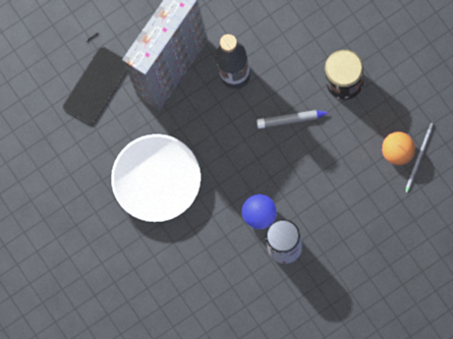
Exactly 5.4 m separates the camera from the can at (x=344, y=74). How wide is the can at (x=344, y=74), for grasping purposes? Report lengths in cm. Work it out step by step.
Depth = 540.0 cm (as stated)
Endpoints: (326, 74), (362, 74)
Apparent size = 362 - 326 = 36 px
Focal length: about 2090 px
Actual size = depth * apparent size / focal length = 540.0 * 36 / 2090 = 9.3 cm
